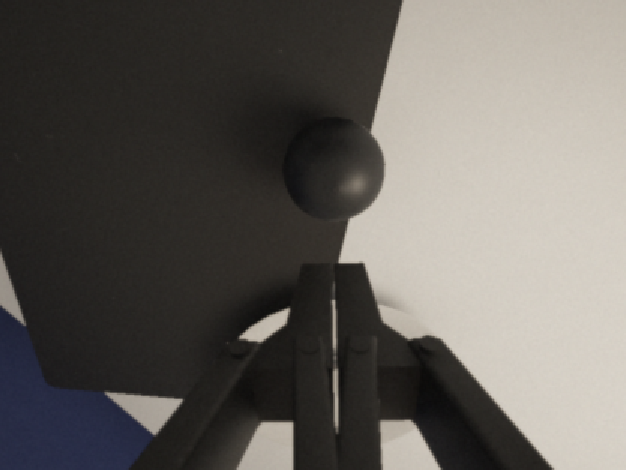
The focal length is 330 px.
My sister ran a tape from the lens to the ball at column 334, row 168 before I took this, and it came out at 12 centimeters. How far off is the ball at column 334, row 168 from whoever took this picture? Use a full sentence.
The ball at column 334, row 168 is at a depth of 12 centimeters.
